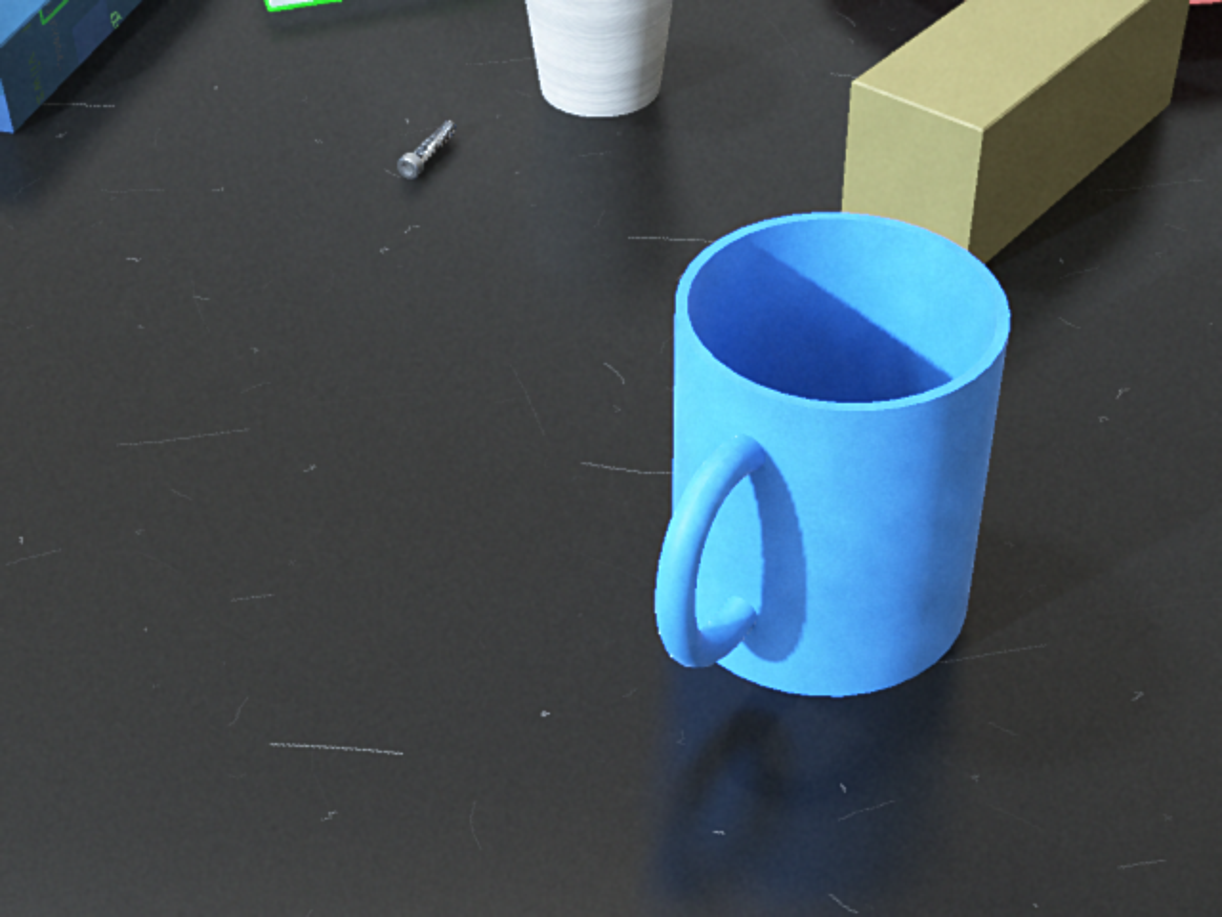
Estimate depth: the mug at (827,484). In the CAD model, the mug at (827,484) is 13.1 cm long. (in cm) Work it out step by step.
Physical size = 13.1 cm (from the question)
Opposite edges: (800, 691), (853, 215)
Size in the image = √((853 − 800)² + (691 − 215)²) = 479 px
Focal length ≈ 1990 px
Depth = focal length × physical size / size in the image = 1990 × 13.1 / 479 = 54.4 cm
